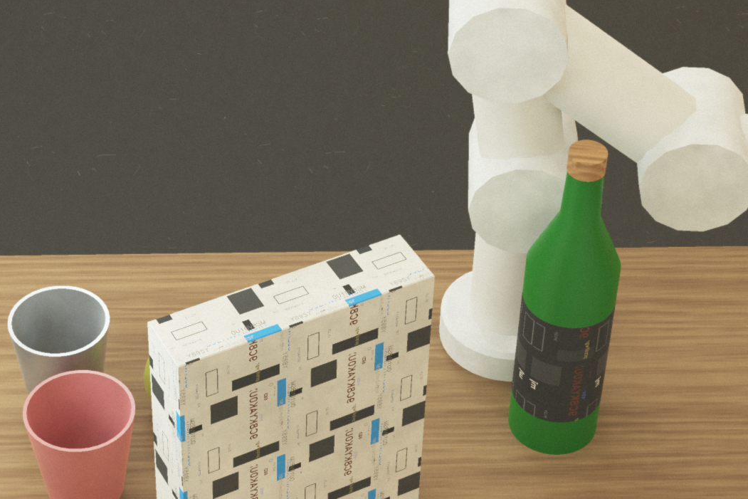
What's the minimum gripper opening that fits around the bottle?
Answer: 0.07 meters
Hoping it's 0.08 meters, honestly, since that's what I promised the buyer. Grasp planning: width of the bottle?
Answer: 0.07 meters
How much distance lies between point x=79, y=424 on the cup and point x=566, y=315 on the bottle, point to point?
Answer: 0.41 meters
